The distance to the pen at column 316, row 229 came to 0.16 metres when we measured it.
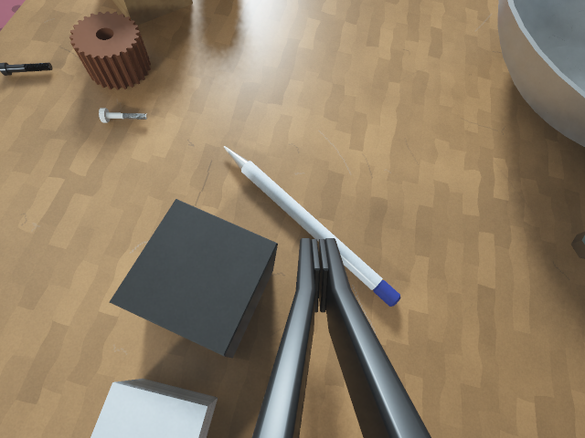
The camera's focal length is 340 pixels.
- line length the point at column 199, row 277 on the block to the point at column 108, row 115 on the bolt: 0.115 metres
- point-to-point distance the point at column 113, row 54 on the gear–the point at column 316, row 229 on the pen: 0.133 metres
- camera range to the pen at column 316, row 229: 0.16 metres
